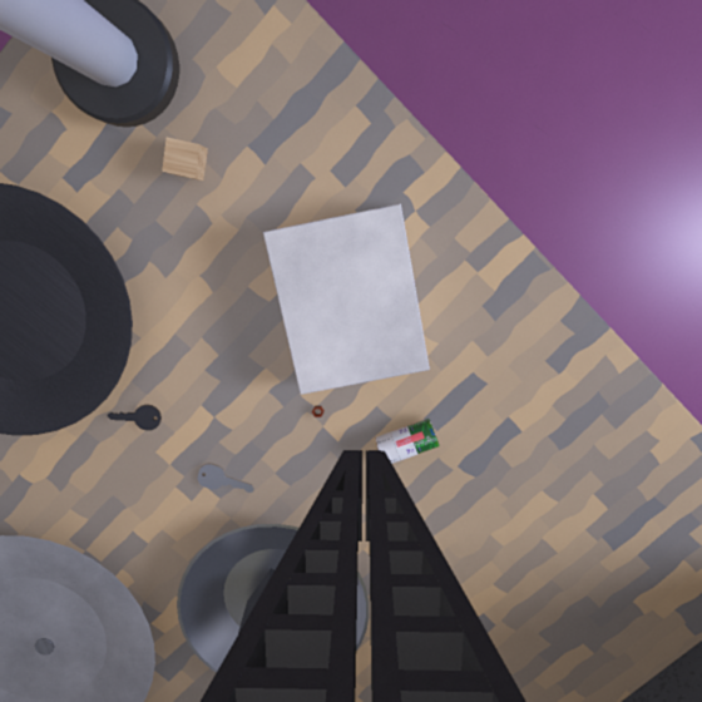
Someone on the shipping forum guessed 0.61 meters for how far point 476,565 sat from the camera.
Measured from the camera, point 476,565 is 0.52 meters away.
